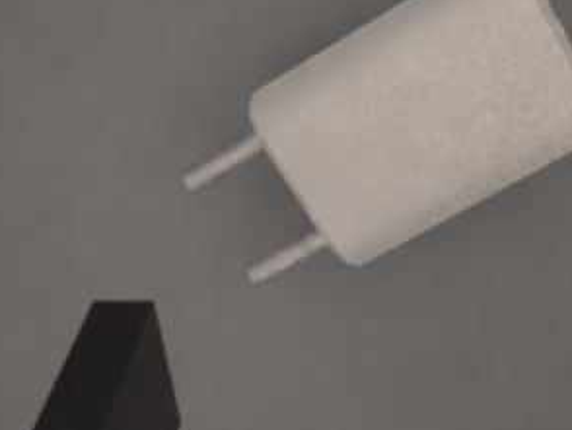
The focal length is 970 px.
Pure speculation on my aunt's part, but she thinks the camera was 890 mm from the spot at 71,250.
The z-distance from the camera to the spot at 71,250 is 183 mm.
